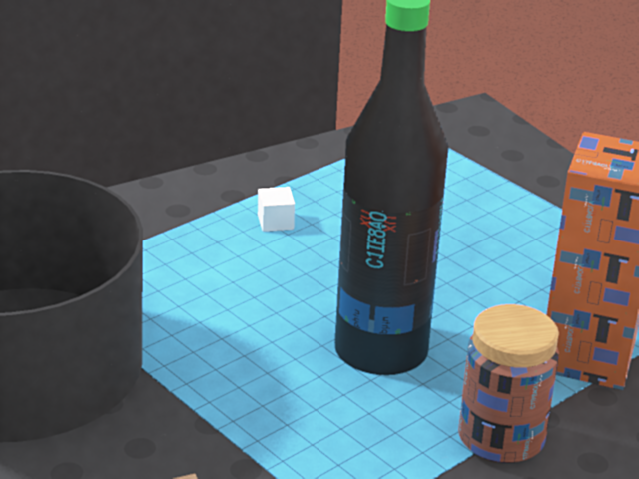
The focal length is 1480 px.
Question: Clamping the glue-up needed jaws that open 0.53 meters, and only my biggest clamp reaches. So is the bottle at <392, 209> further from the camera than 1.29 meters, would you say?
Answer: No

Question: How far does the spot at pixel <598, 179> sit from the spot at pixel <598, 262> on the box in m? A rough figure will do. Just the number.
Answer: 0.07

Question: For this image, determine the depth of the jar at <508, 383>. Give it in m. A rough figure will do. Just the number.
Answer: 1.03

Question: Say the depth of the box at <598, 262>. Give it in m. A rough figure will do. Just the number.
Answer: 1.11

